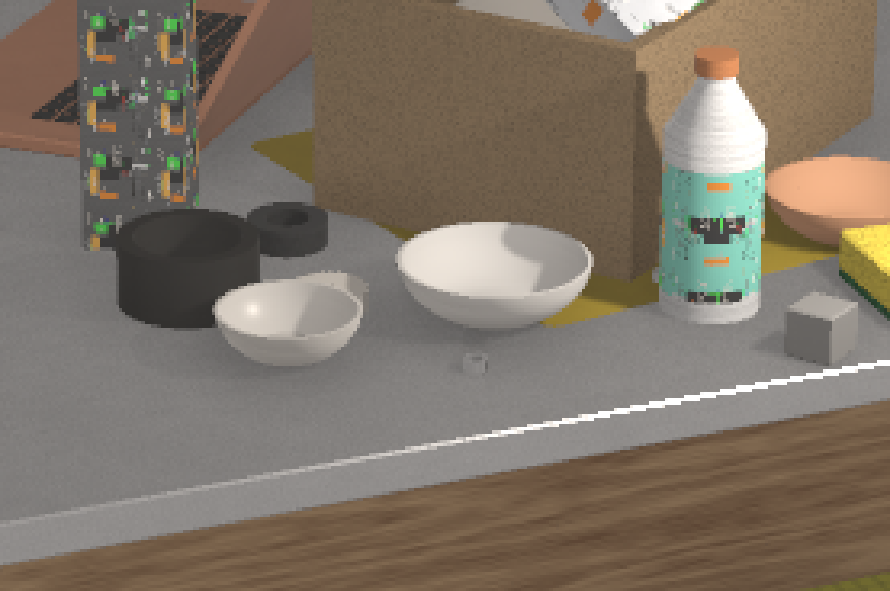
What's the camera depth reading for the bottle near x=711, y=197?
3.1 metres or so.
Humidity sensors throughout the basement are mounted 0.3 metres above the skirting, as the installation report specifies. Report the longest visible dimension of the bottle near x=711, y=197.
0.2 metres end to end.
